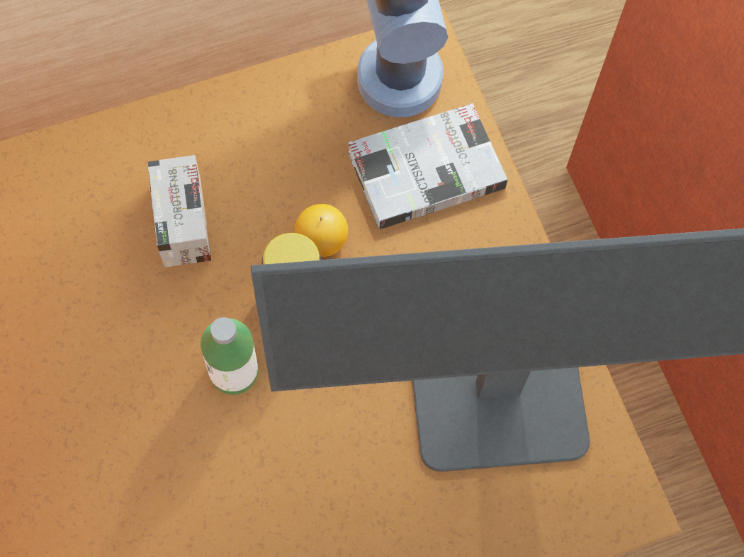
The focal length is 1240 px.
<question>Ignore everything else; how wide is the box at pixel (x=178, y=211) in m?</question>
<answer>Probably around 0.07 meters.</answer>
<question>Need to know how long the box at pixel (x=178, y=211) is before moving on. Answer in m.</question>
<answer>0.14 meters.</answer>
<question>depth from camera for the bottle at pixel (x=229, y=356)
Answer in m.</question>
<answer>1.51 meters or so.</answer>
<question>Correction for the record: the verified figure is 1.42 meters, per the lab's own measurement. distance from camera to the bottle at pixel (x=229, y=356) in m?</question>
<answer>According to the information above, 1.42 meters.</answer>
